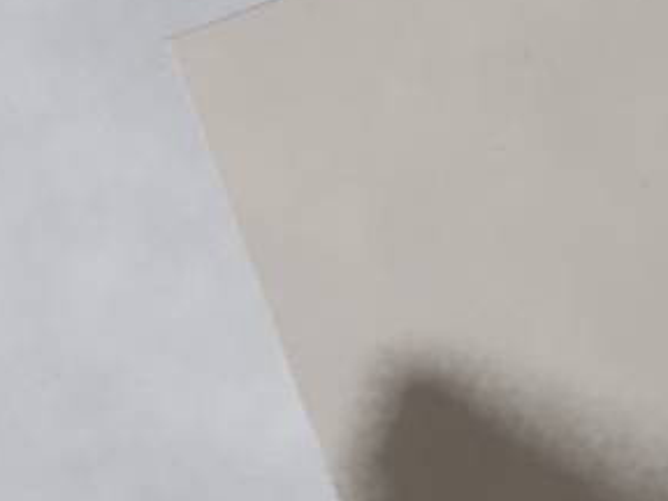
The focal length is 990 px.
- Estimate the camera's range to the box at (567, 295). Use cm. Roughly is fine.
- 18 centimeters
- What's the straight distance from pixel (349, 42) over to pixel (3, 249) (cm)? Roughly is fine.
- 13 centimeters
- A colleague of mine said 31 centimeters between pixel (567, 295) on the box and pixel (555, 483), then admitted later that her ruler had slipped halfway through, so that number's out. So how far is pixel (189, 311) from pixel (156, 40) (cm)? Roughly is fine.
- 7 centimeters
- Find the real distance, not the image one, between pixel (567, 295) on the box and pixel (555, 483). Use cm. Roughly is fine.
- 4 centimeters
